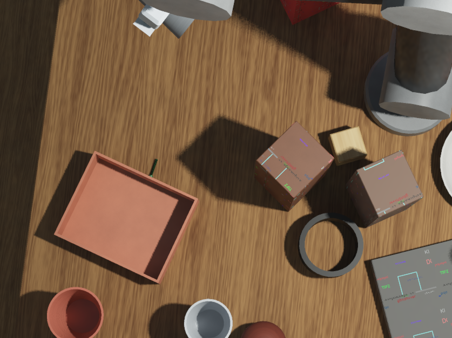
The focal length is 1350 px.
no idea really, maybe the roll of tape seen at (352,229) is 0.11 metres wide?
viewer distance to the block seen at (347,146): 1.95 metres
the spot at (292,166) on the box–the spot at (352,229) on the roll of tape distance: 0.21 metres
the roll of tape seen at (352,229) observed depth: 1.94 metres
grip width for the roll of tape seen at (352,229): 0.09 metres
